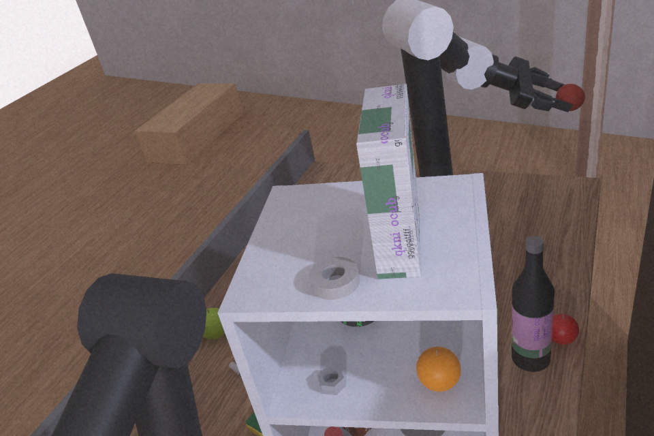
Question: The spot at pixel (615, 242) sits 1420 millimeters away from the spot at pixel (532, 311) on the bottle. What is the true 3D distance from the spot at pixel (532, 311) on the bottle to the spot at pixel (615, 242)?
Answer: 1420 millimeters

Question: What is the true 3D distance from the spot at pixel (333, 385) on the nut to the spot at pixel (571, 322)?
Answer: about 520 millimeters

